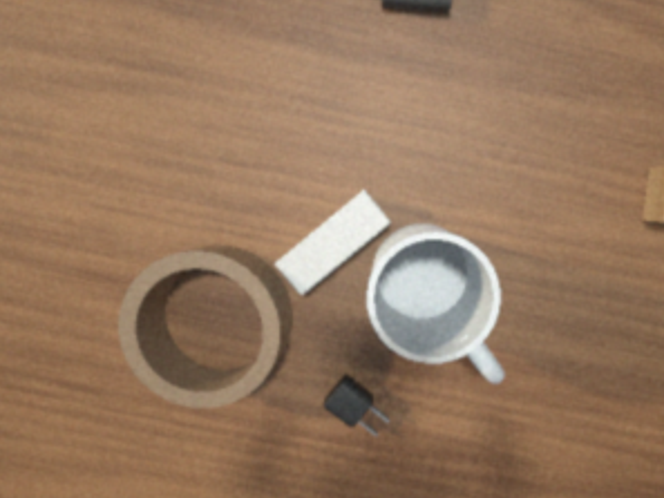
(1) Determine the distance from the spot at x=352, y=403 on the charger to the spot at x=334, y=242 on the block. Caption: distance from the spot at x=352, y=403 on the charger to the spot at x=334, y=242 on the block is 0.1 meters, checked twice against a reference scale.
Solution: 0.1 meters
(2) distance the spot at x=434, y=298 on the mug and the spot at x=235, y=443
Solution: 0.161 meters
